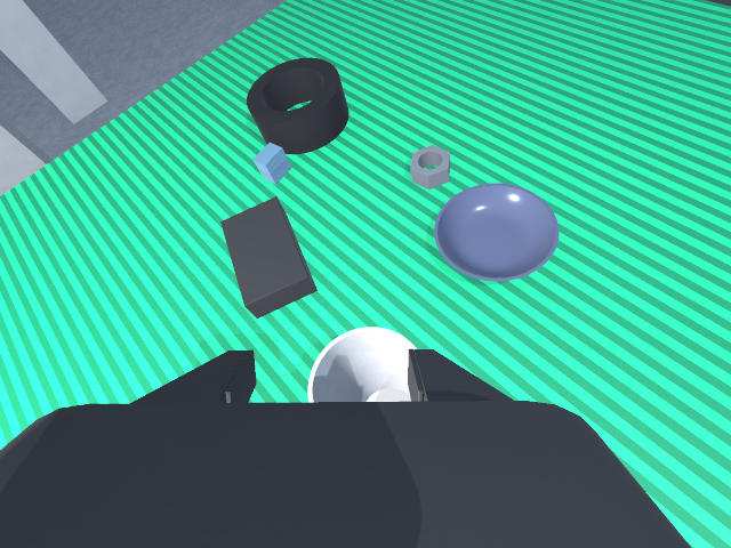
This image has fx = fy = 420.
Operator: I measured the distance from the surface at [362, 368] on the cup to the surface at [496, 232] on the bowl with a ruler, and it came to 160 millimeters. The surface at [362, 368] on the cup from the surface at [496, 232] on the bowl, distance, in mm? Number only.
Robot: 160
